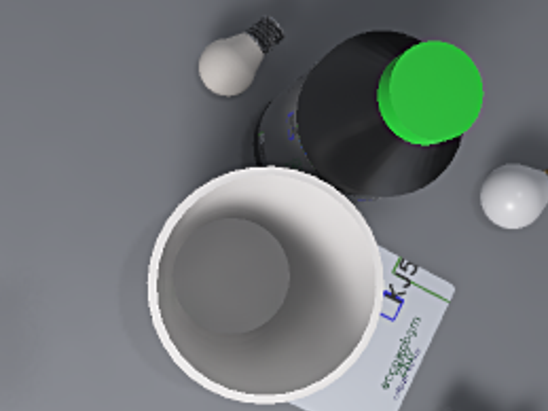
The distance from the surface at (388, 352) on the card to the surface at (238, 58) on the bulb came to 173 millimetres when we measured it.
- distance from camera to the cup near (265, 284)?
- 509 millimetres
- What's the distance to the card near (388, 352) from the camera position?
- 522 millimetres
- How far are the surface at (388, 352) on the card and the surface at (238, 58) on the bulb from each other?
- 173 millimetres
